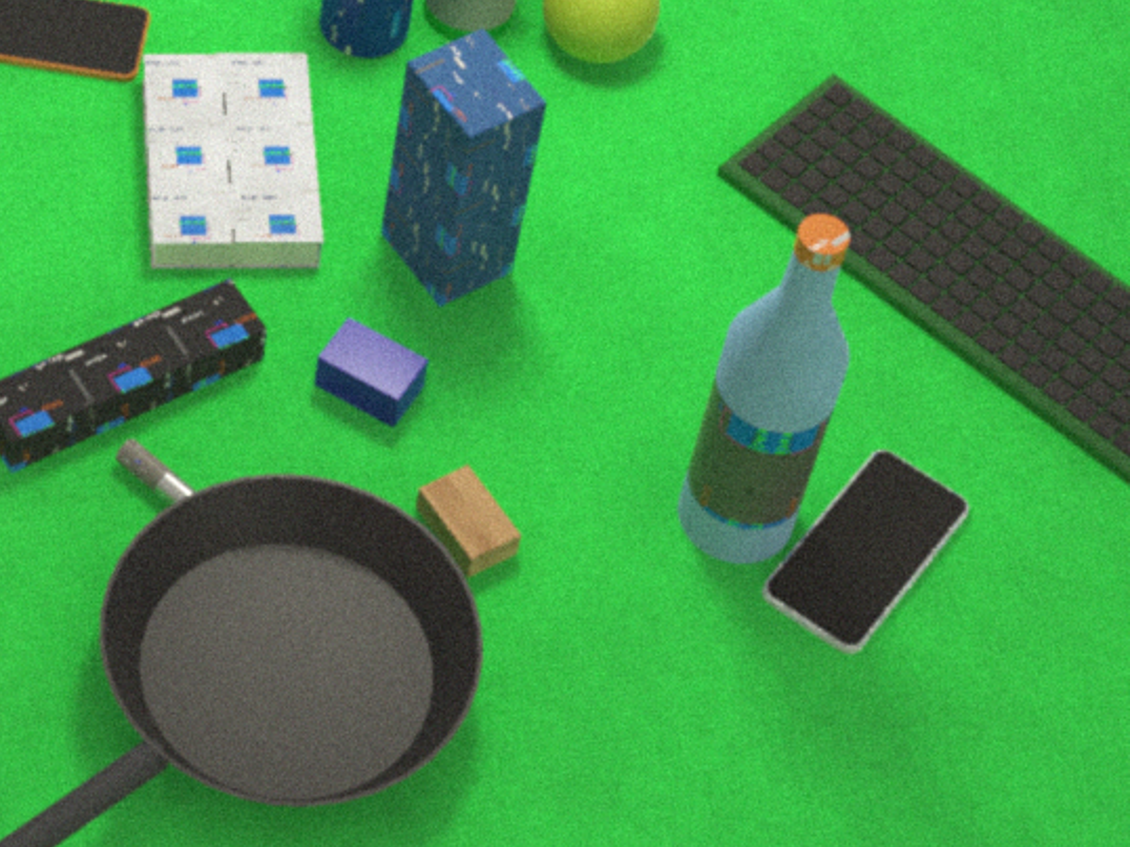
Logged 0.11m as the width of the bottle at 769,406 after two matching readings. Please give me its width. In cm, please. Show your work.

Actual span = 11.0 cm, as given
No estimate is needed, so the answer is 11.0 cm.
